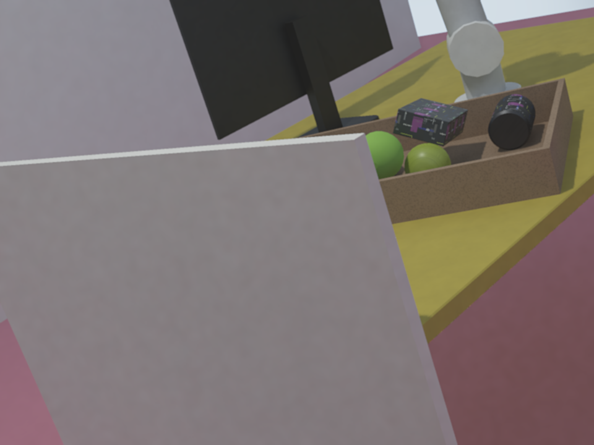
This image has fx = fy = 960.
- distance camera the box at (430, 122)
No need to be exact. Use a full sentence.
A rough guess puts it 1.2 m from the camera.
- The z-distance from the camera to the box at (430, 122) is 1.6 m.
